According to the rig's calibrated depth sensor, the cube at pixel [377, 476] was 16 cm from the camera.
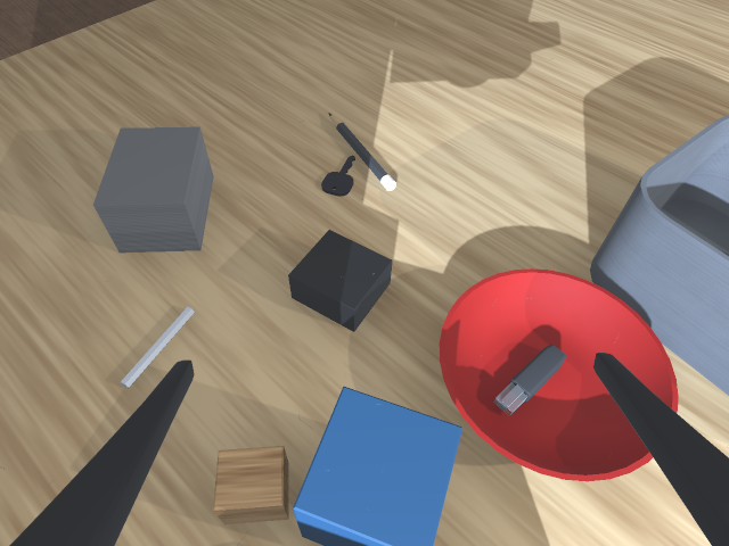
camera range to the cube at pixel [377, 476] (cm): 16
